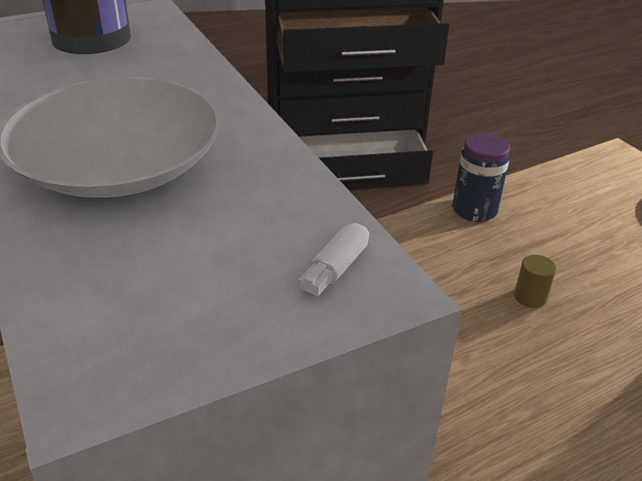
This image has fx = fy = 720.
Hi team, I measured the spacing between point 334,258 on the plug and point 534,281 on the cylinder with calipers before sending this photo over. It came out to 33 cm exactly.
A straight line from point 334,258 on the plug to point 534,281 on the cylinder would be 33 cm long.
